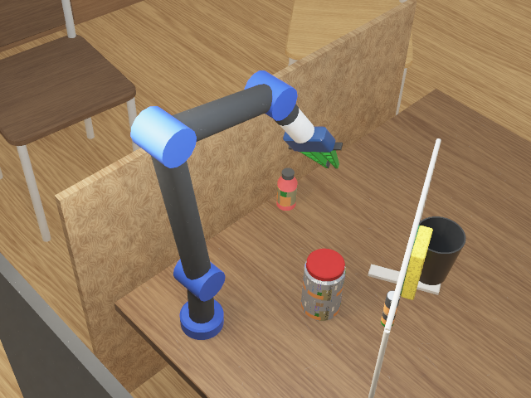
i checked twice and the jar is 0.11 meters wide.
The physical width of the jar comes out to 0.11 meters.
